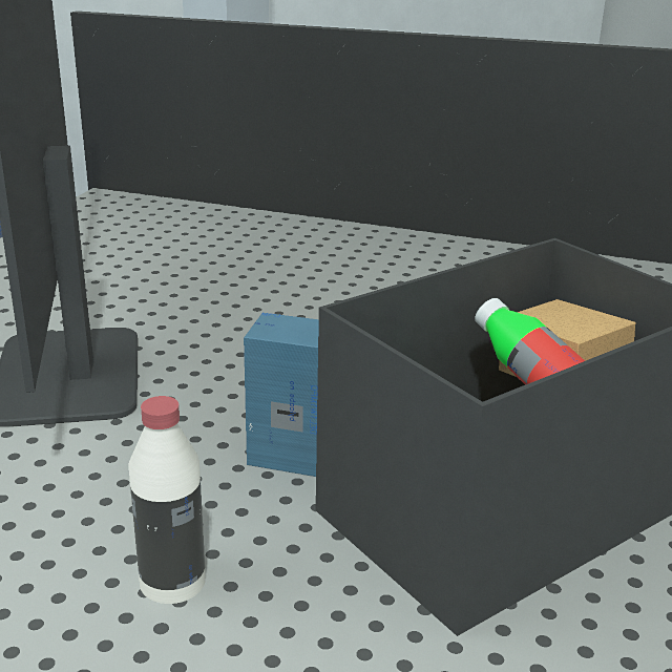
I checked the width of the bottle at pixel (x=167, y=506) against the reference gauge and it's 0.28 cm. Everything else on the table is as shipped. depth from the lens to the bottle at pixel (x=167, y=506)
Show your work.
0.28 cm can't be right, so I'll go by the picture.
True size ≈ 5.5 cm
Edges: (133, 502), (201, 497)
Size in the image = √((201 - 133)² + (502 - 497)²) = 68 px
Focal length ≈ 930 px
Depth = focal length · true size / size in the image = 930 · 5.5 / 68 = 75.2 cm
